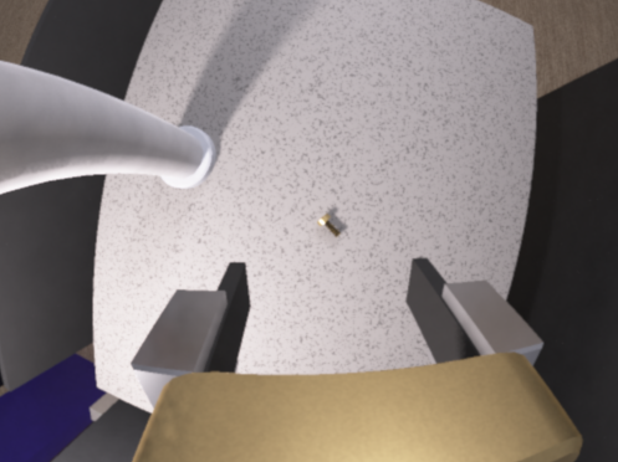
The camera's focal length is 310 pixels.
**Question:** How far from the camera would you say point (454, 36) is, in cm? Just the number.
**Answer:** 38.5

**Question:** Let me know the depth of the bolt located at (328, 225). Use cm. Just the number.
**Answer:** 40.1

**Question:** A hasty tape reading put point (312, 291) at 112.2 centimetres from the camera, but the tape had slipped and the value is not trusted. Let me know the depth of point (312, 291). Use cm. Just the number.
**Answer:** 42

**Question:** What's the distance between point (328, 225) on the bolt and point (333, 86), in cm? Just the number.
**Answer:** 19.9

